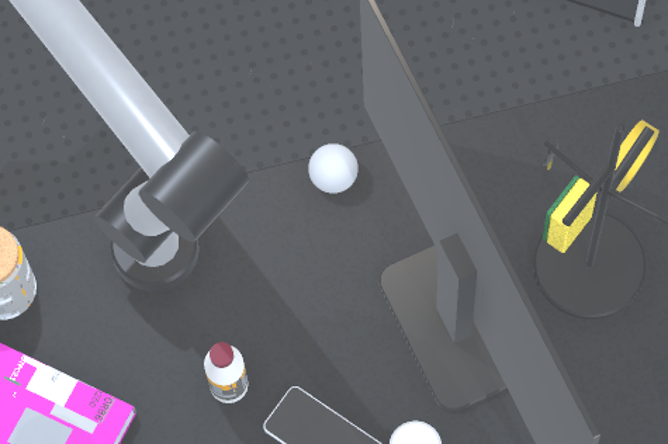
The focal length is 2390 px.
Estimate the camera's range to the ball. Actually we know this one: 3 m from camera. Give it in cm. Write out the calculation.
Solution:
Depth = 300.0 cm, as given
No estimate is needed, so the answer is 300.0 cm.
